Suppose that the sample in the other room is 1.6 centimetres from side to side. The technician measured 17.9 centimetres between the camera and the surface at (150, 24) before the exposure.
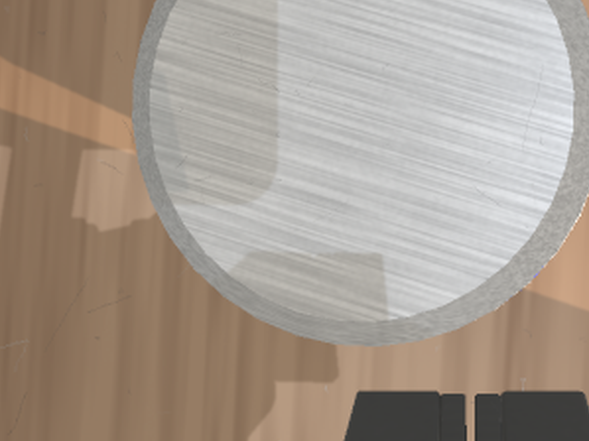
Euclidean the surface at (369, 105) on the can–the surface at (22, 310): 17 centimetres
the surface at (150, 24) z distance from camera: 17.9 centimetres
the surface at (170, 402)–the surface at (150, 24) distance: 14.9 centimetres
